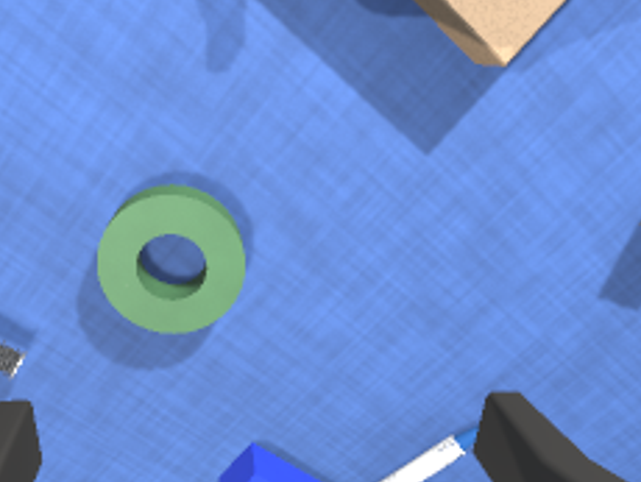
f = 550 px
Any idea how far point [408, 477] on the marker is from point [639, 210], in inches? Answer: 7.1
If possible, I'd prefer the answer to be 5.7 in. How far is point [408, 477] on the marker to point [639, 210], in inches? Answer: 7.1
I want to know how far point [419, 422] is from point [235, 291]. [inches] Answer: 5.6
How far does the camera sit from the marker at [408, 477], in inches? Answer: 12.5
